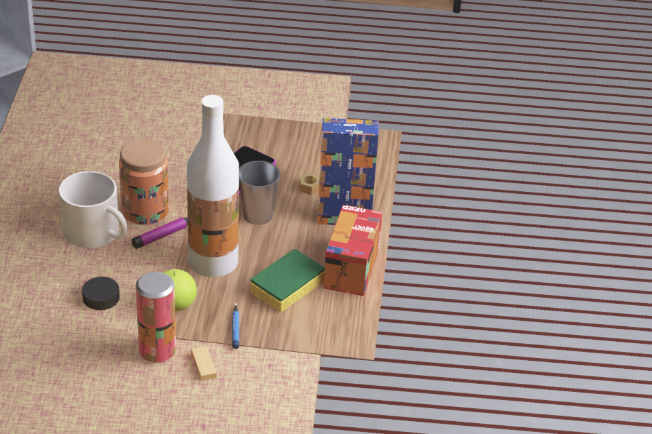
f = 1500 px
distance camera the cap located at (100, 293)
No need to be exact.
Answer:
about 2.2 m
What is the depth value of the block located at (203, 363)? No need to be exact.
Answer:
about 2.1 m
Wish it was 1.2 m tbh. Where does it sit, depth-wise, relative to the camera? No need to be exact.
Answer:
about 2.1 m
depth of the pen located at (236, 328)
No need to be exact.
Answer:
about 2.2 m
